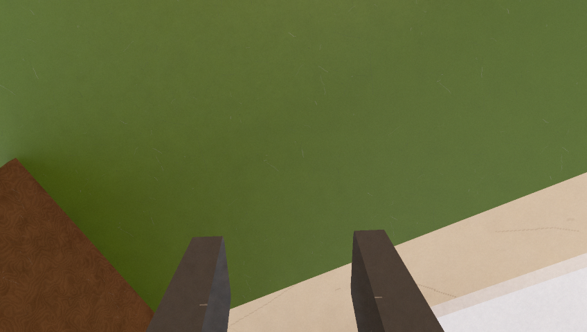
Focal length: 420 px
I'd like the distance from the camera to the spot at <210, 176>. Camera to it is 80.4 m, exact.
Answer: About 80.4 centimeters, going by the photo. Is 80.4 m a typo?
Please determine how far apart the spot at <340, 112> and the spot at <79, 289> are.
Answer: Somewhere around 59 centimeters.
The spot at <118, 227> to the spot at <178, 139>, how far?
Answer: Around 24.5 centimeters, point to point.
